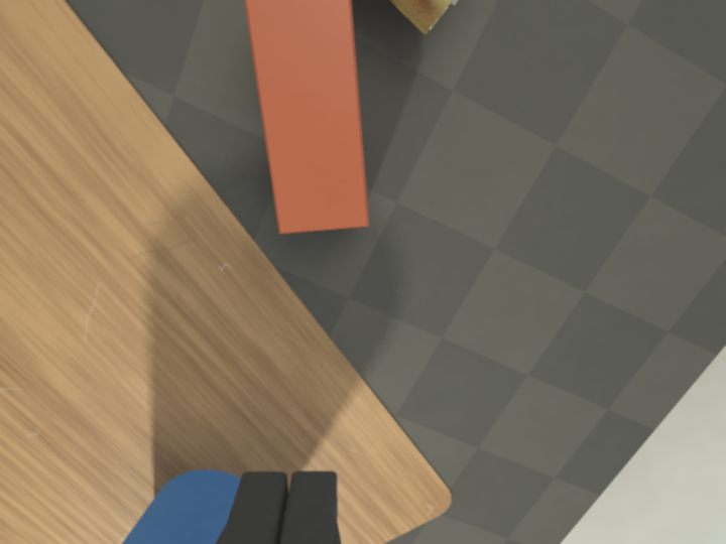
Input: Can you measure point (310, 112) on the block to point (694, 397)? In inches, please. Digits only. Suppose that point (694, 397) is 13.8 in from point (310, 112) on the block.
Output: 13.8
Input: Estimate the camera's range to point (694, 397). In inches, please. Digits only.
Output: 12.6
